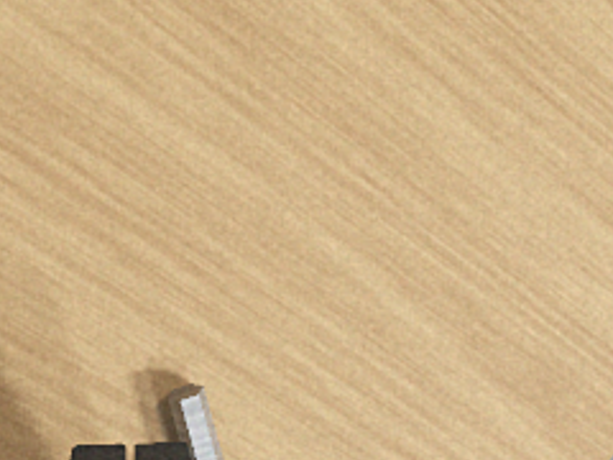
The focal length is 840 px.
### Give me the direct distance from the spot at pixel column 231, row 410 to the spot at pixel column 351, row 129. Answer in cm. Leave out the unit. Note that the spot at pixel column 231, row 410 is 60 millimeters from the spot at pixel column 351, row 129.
6

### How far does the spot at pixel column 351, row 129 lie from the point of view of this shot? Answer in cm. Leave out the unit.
16.7

